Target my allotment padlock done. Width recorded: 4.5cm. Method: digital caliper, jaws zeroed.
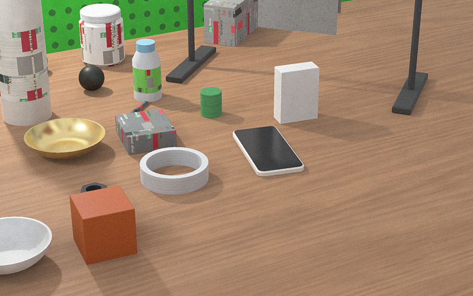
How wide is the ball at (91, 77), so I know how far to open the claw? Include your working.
Distance from the camera ≈ 151.8 cm
Edges: (82, 87), (100, 68)
Size in the image = √((100 - 82)² + (87 - 68)²) = 26 px
Focal length ≈ 930 px
Physical size = distance from the camera · size in the image / focal length = 151.8 · 26 / 930 = 4.2 cm
